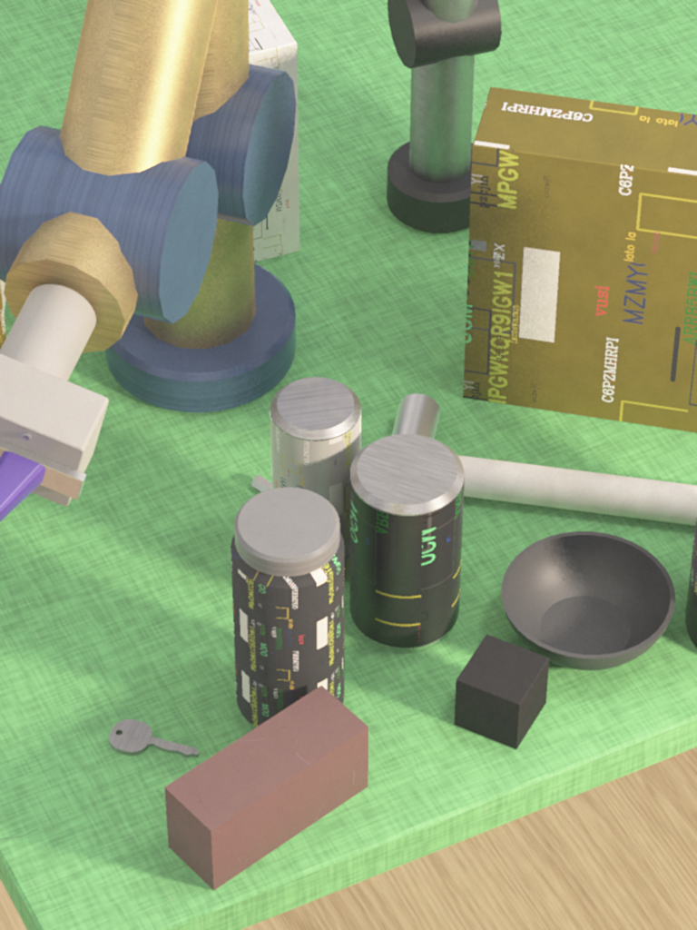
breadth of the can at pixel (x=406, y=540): 0.07 m
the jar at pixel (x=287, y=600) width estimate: 0.06 m
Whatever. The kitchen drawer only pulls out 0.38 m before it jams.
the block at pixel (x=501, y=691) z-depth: 1.74 m
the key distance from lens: 1.76 m
